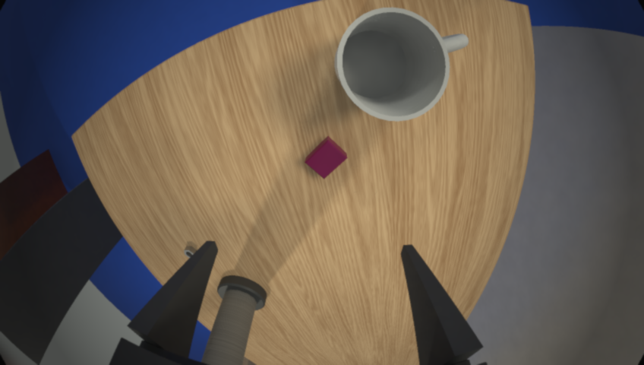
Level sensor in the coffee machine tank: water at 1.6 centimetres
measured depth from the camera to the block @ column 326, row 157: 21.6 centimetres
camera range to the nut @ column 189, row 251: 30.5 centimetres
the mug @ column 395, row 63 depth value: 17.9 centimetres
